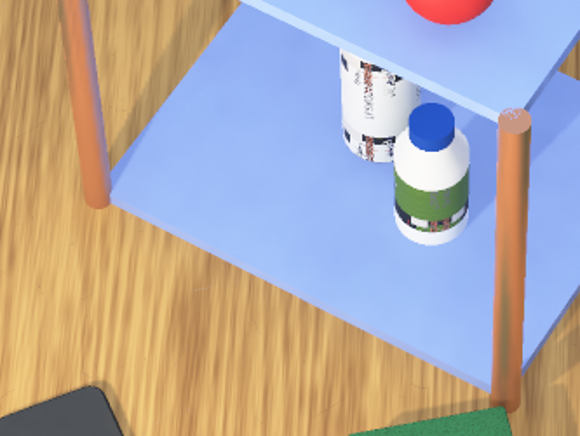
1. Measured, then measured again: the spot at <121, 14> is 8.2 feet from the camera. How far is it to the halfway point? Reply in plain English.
That would be 4.1 feet.
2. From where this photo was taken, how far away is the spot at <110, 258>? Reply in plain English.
7.8 feet from the camera.
